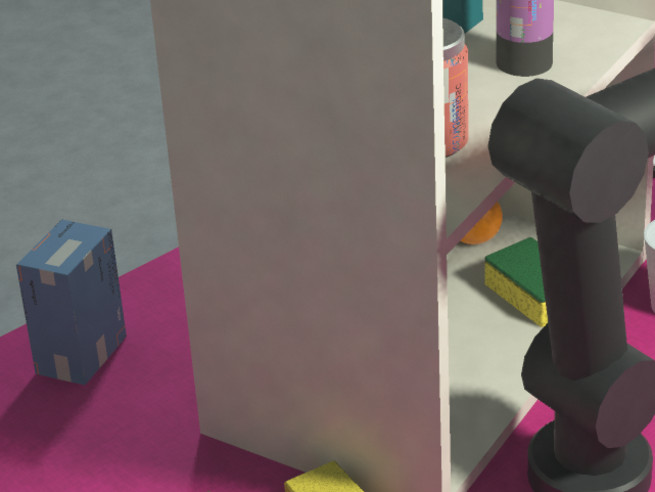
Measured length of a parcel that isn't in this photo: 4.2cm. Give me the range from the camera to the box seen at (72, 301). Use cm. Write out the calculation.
Physical span ≈ 18.0 cm
Edges: (60, 221), (83, 383)
Span in pixels = √((83 - 60)² + (383 - 221)²) = 164 px
Focal length ≈ 1690 px
Distance = focal length · physical span / span in pixels = 1690 · 18.0 / 164 = 185.5 cm
